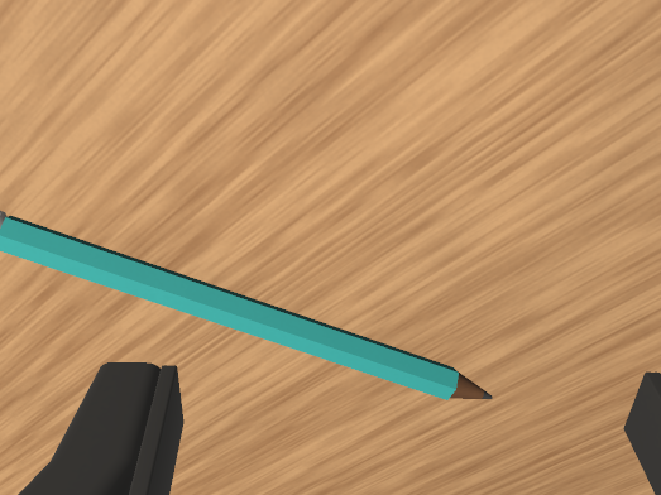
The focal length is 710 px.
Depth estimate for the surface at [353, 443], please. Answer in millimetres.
163 mm
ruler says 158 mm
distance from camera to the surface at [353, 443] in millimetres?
158 mm
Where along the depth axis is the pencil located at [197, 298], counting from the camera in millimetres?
127 mm
